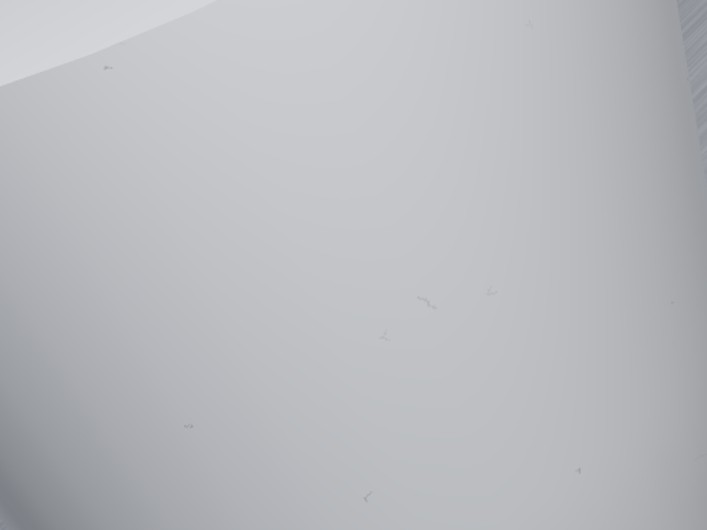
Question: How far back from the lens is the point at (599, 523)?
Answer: 30.9cm

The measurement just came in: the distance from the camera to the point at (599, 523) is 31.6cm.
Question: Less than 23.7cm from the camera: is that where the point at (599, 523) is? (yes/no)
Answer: no

